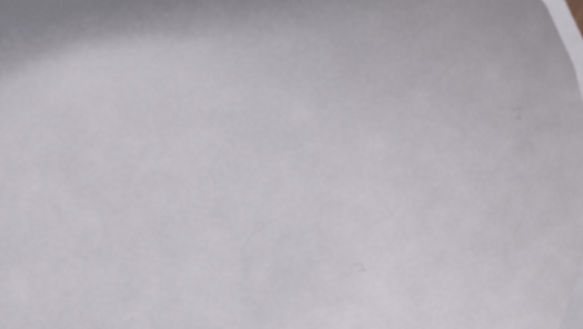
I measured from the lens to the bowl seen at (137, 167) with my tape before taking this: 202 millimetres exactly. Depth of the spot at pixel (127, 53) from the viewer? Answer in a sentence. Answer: It's 212 millimetres away.
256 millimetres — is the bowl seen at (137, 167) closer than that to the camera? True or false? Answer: true
